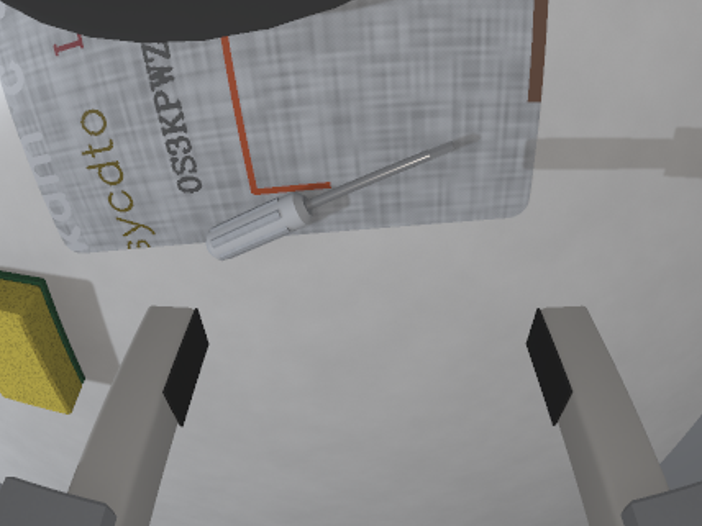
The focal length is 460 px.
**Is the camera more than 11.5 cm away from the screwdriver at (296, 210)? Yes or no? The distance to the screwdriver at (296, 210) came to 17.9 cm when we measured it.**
Yes.

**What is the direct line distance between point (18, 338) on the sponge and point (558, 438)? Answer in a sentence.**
I get 39.7 cm.

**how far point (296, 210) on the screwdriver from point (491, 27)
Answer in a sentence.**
It comes to 10.3 cm.

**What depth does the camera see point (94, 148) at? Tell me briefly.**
17.4 cm.

